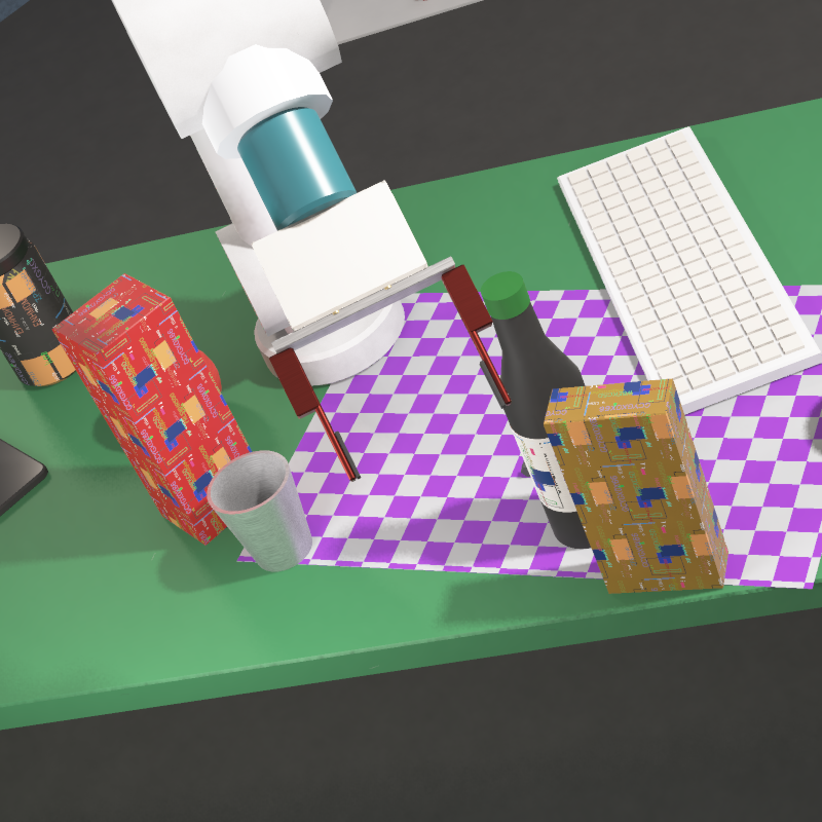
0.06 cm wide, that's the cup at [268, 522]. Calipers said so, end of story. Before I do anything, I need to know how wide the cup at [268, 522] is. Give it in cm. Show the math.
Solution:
0.06 cm can't be right, so I'll go by the picture.
Depth ≈ 145.9 cm
Endpoints: (226, 524), (300, 500)
Apparent span = √((300 − 226)² + (524 − 500)²) = 78 px
Focal length ≈ 1920 px
Physical span = depth × apparent span / focal length = 145.9 × 78 / 1920 = 5.9 cm
